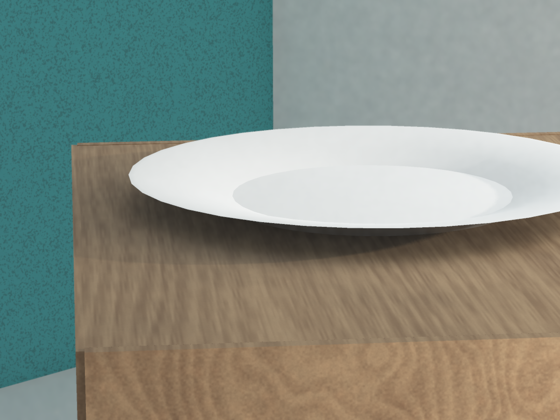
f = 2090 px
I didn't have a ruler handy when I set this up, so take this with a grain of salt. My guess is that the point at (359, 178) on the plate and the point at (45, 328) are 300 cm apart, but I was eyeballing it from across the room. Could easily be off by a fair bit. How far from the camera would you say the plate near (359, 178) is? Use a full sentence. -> Seen from the camera, the plate near (359, 178) lies at a depth of 112.1 cm.
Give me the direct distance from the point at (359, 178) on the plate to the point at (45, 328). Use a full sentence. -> The Euclidean distance from the point at (359, 178) on the plate to the point at (45, 328) measures 363.3 cm.
